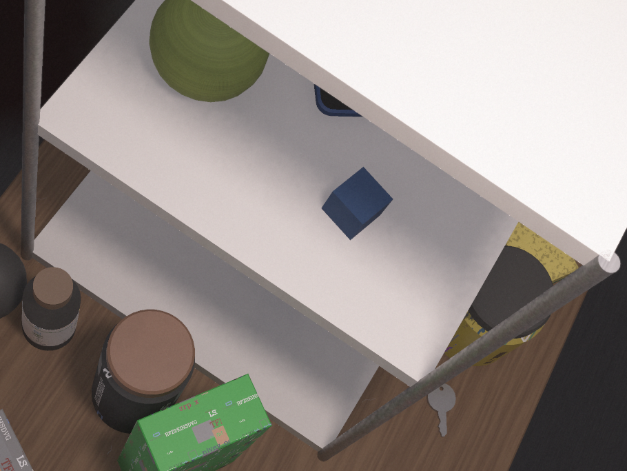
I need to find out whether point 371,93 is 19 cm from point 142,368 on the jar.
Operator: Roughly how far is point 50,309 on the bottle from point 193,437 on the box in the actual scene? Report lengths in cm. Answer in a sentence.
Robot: The segment joining point 50,309 on the bottle and point 193,437 on the box has a length of 16.5 cm.
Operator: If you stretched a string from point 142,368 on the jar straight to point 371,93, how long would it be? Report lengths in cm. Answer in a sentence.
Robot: Measured in 3D, the distance from point 142,368 on the jar to point 371,93 is 37.1 cm.
